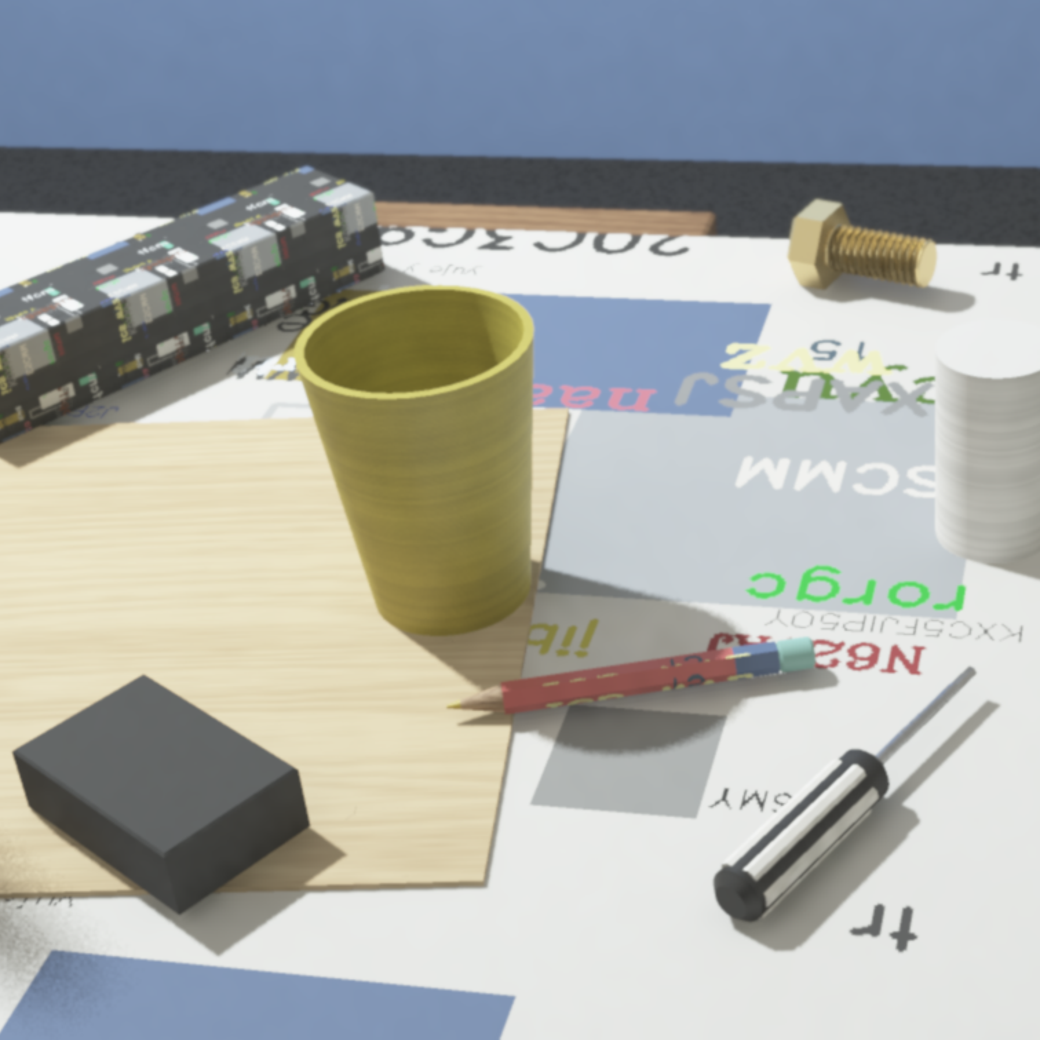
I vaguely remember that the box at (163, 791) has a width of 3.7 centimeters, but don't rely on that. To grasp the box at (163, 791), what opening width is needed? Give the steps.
Depth: about 58.9 cm
Edge pixels: (108, 862), (213, 717)
Span in the image = sqrt((213 - 108)^2 + (862 - 717)^2) = 179 px
Focal length: about 2100 px
Actual span = depth * span in the image / focal length = 58.9 * 179 / 2100 = 5.0 cm
